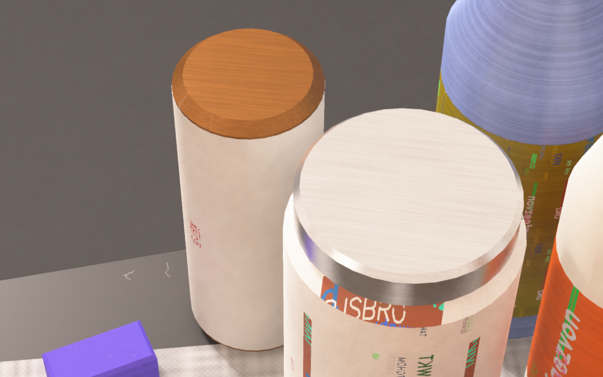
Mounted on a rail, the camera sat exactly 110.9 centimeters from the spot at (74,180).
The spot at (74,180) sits 110.9 centimeters from the camera.
